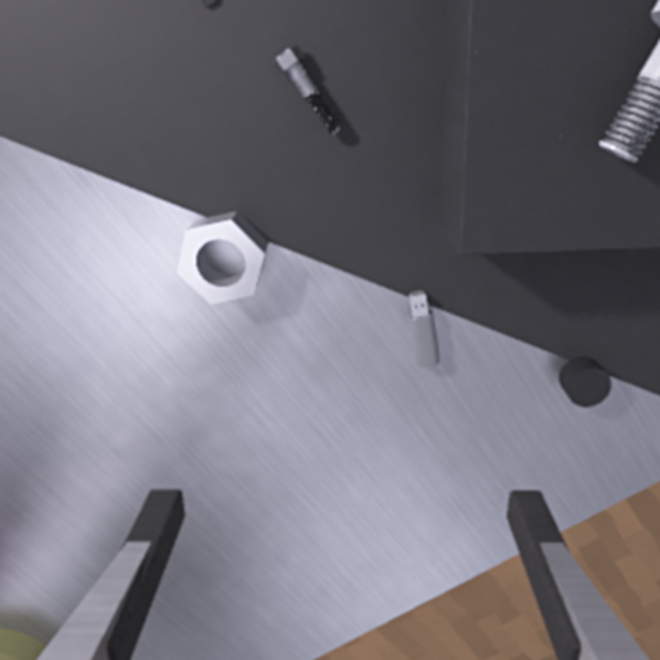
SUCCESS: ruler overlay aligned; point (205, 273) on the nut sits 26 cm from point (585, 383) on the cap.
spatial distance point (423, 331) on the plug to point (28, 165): 26.1 cm
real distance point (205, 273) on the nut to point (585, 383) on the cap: 26 cm
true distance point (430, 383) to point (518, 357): 6.3 cm
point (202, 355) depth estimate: 42.3 cm
